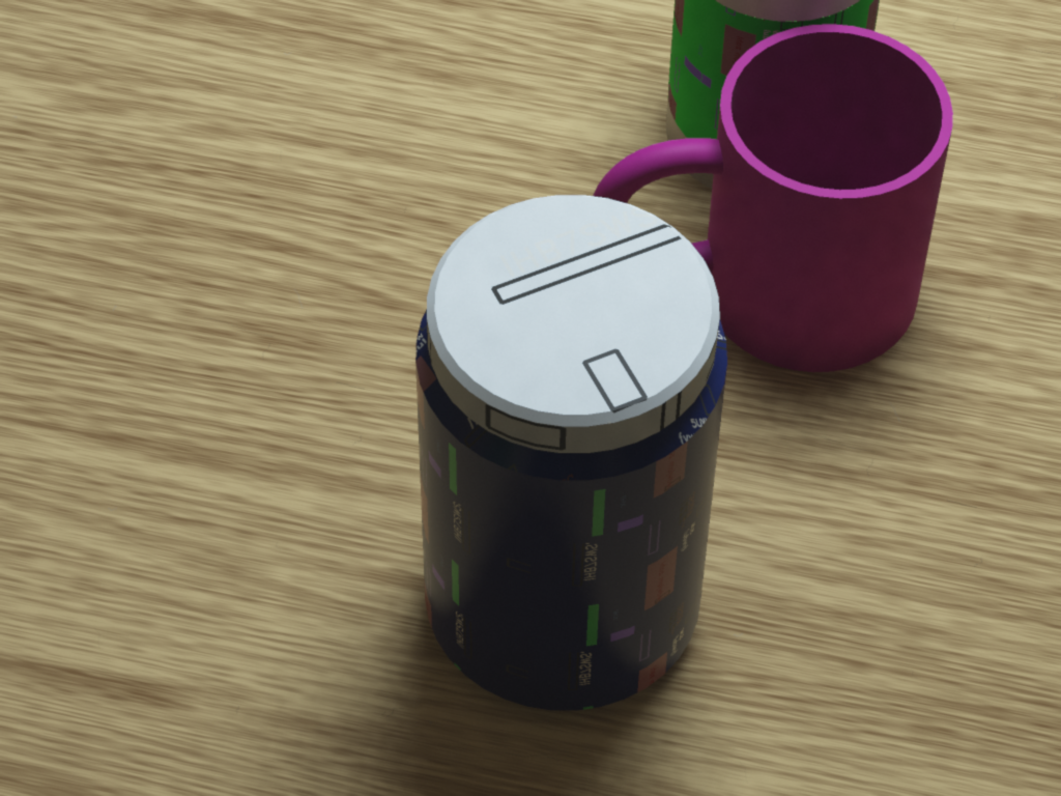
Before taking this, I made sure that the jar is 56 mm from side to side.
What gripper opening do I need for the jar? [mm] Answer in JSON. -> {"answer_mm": 56}
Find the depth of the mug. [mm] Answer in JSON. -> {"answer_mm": 589}
